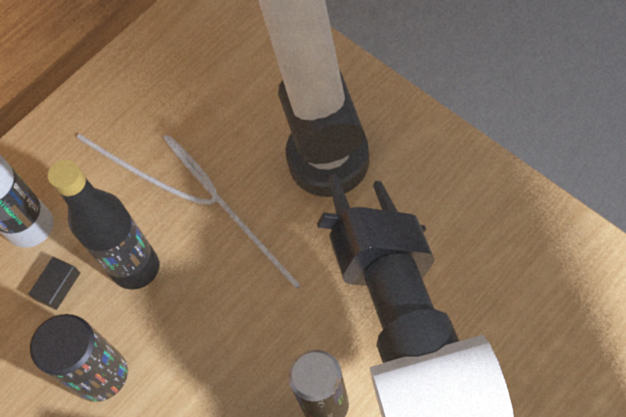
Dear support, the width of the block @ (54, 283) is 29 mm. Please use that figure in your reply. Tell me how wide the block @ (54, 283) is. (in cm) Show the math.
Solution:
Physical size = 2.9 cm (as stated)
There's nothing to calculate: the width is 2.9 cm.
